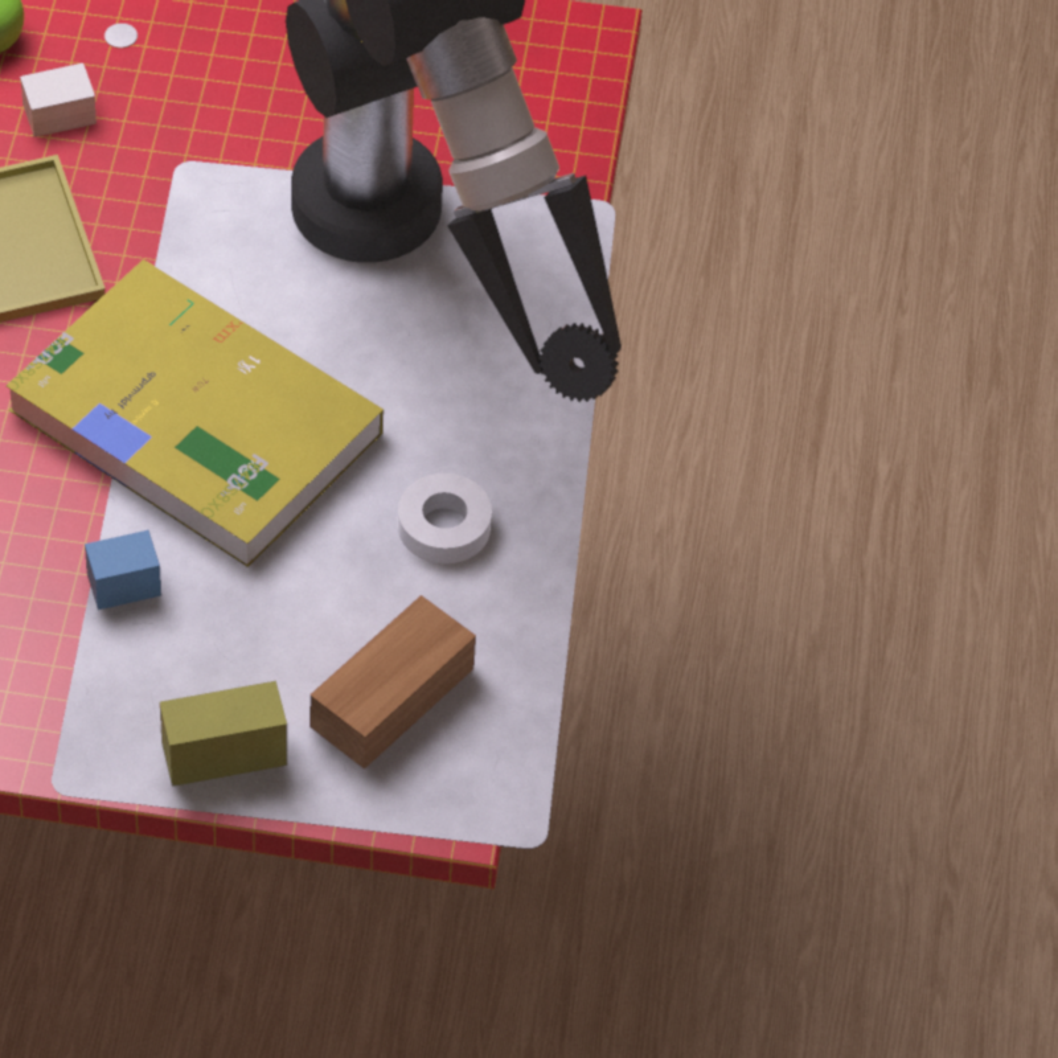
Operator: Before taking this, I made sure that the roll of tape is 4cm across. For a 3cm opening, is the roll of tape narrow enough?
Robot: no
